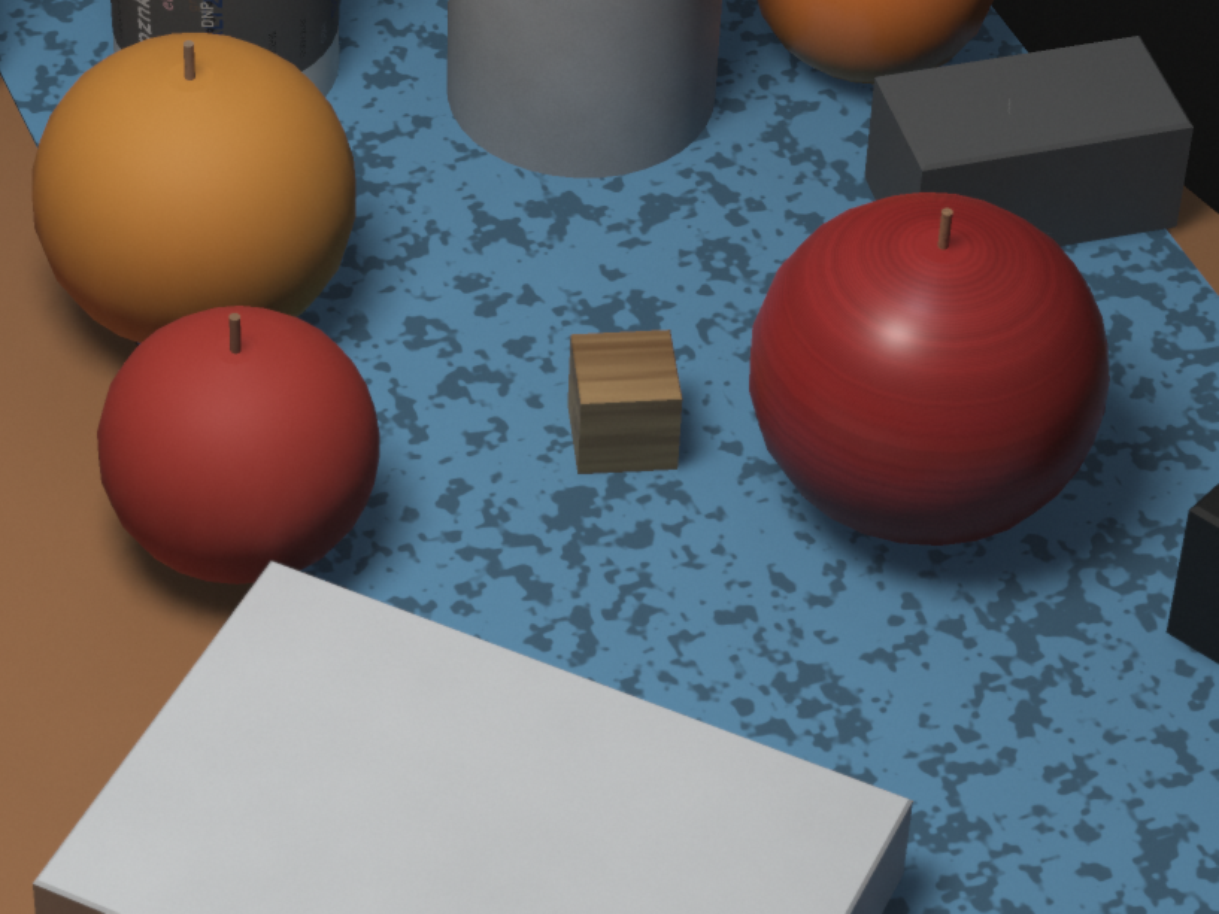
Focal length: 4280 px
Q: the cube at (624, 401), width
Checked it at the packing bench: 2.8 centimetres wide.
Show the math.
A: Physical size ≈ 2.8 cm, as given
There's nothing to calculate: the width is 2.8 cm.
